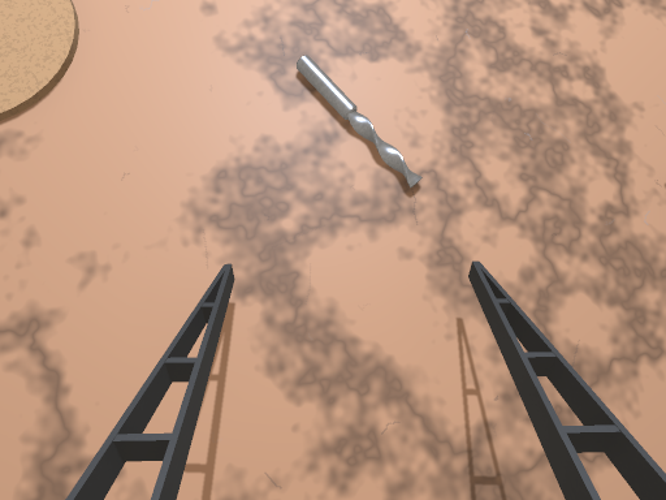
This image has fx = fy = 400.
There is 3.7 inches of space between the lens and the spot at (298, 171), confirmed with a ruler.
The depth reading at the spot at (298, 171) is 3.7 inches.
